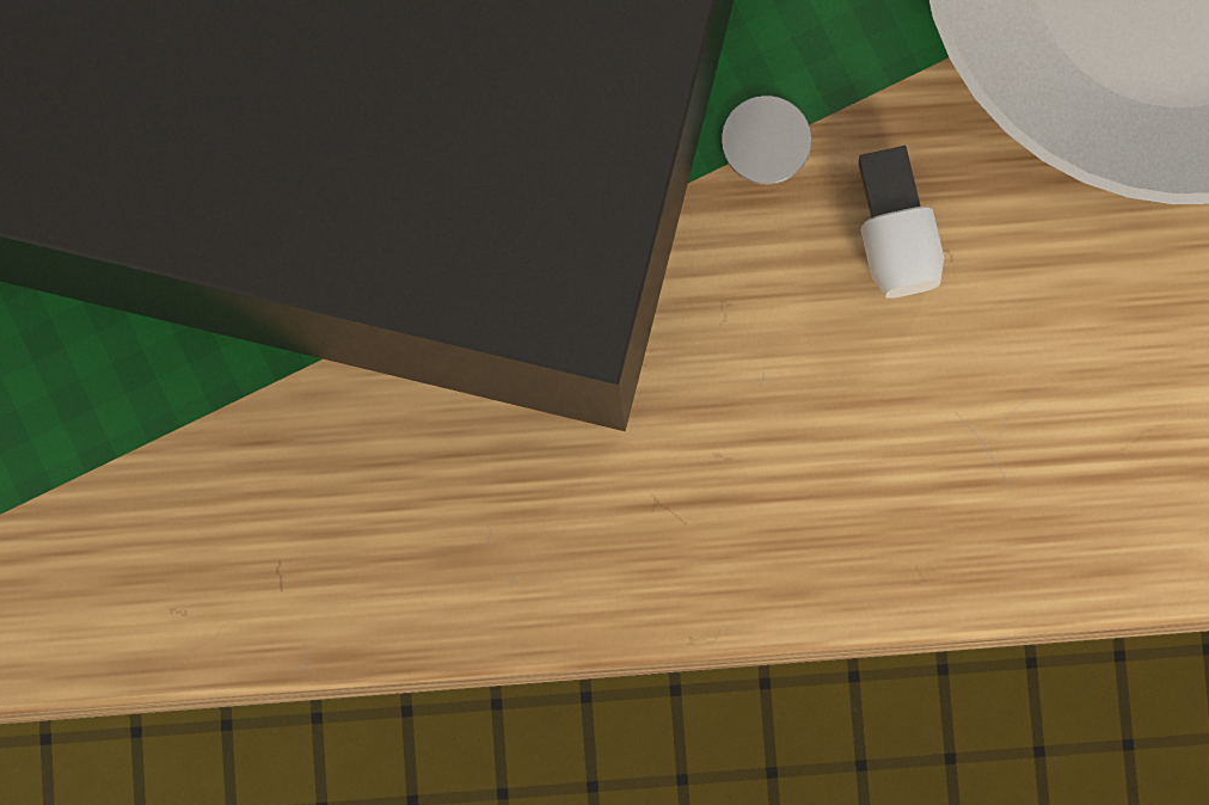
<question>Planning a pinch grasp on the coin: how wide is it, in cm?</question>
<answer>~2.4 cm.</answer>
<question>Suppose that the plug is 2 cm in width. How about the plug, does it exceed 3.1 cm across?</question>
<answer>No.</answer>
